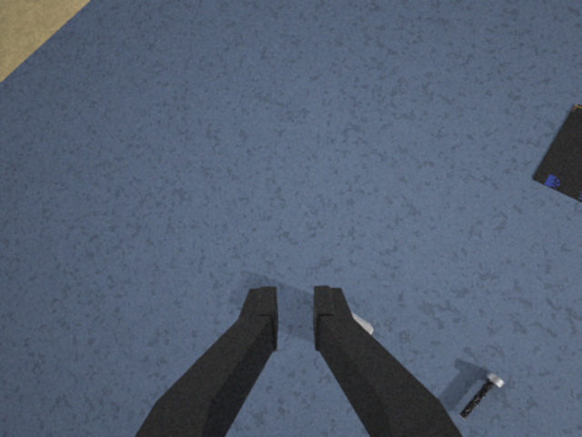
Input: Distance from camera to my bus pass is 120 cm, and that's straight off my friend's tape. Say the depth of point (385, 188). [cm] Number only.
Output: 25.8
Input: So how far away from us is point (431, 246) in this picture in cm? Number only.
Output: 24
